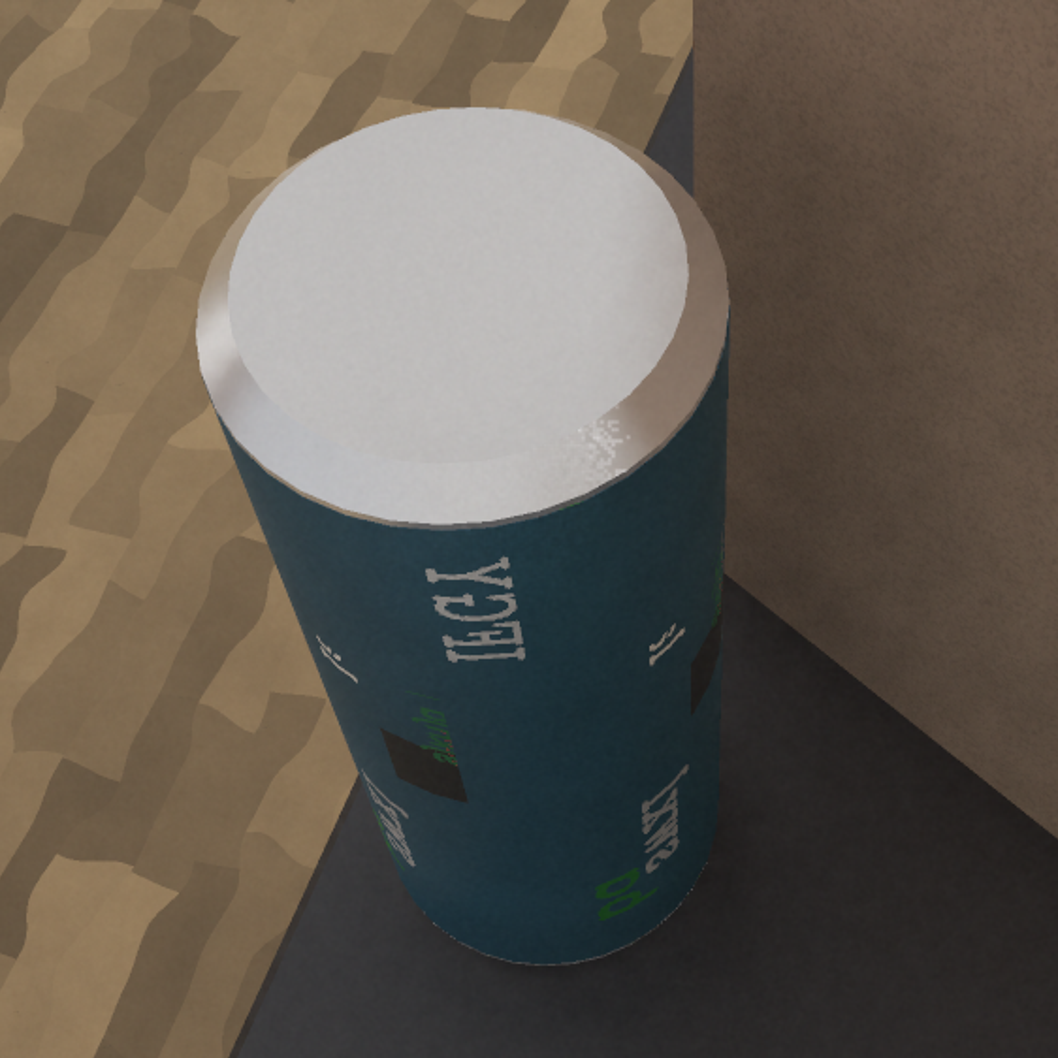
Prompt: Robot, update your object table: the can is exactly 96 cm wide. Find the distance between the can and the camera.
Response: 16.3 cm

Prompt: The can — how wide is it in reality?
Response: That 96 cm doesn't fit this picture. I'd estimate 5.2 cm.

